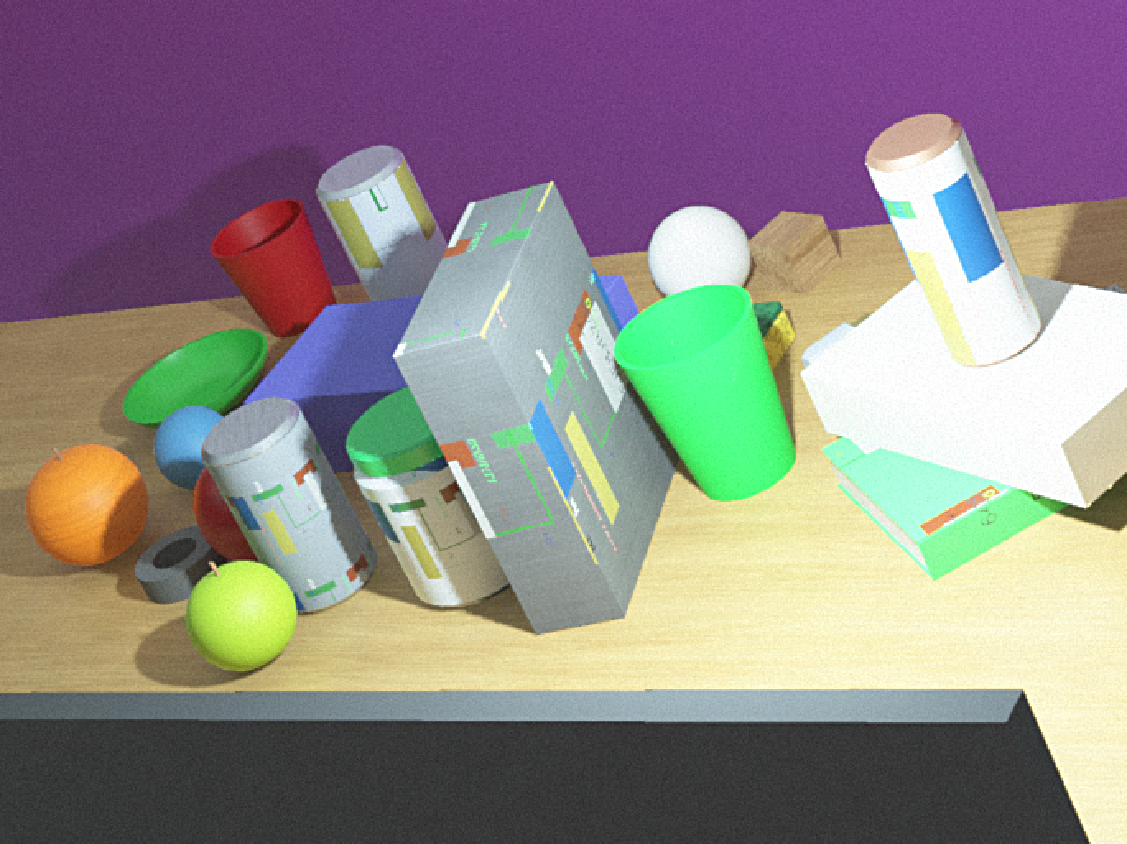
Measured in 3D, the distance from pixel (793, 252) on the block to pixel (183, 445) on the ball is 1.4 feet.
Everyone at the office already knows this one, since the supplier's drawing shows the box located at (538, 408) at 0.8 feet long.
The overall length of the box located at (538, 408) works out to 0.8 feet.
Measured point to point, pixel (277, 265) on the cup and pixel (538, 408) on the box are 1.9 feet apart.
